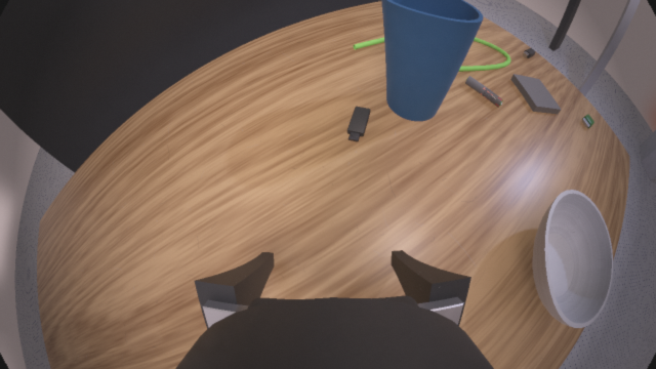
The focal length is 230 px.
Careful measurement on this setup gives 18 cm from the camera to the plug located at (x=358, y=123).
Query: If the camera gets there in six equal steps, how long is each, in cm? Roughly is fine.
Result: 3 cm
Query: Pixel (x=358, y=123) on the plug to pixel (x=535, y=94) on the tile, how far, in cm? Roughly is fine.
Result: 23 cm
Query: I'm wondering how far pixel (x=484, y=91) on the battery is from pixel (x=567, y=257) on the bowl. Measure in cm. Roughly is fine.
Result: 18 cm
